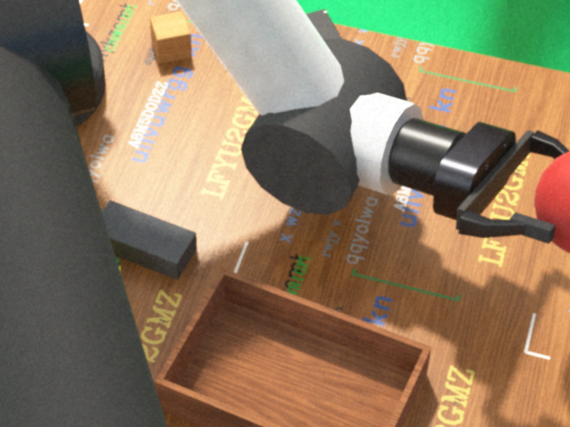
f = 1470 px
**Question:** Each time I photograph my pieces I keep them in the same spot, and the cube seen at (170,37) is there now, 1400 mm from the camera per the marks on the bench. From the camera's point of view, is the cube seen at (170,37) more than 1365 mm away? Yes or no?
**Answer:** yes

